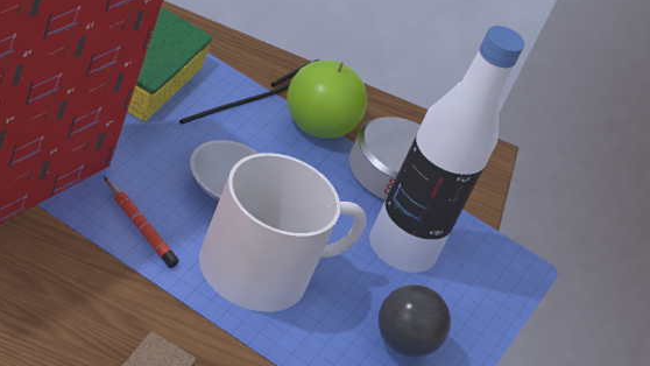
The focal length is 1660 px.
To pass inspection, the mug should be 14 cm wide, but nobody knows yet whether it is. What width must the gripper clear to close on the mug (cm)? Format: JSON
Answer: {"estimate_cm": 12}
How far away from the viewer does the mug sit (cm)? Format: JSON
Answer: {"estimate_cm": 127}
